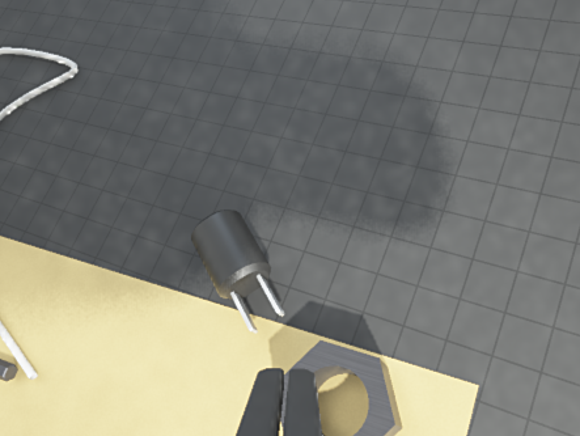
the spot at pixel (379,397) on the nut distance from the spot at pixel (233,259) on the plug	7.8 cm
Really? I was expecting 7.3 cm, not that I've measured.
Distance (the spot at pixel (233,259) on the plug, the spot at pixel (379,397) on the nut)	7.8 cm
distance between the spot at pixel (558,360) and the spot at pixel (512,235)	4.9 cm
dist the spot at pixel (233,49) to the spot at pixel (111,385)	17.9 cm
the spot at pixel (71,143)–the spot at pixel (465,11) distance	21.6 cm
